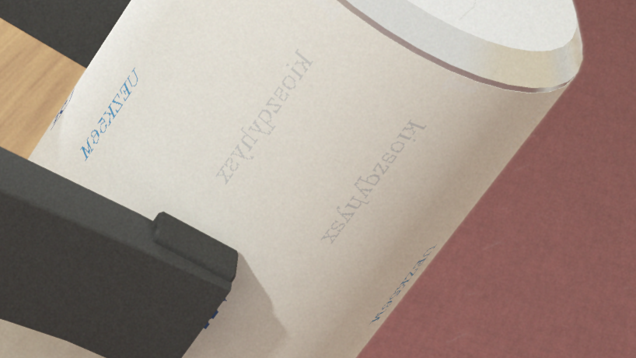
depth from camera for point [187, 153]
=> approximately 370 mm
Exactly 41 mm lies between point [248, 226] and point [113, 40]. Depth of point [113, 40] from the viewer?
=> approximately 384 mm
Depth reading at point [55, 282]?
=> approximately 358 mm
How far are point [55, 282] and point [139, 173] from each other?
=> approximately 24 mm
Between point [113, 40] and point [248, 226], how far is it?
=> 41 mm
